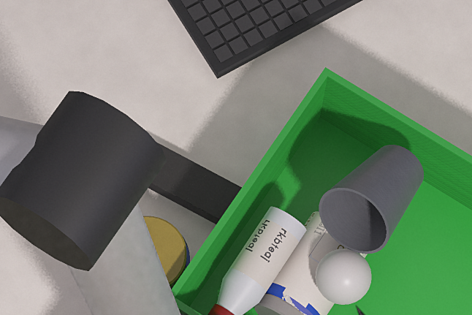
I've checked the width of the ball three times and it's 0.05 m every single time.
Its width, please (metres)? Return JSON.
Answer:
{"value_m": 0.05}
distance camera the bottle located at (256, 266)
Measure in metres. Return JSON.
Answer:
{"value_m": 1.88}
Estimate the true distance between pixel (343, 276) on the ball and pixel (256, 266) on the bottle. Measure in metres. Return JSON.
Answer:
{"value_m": 0.08}
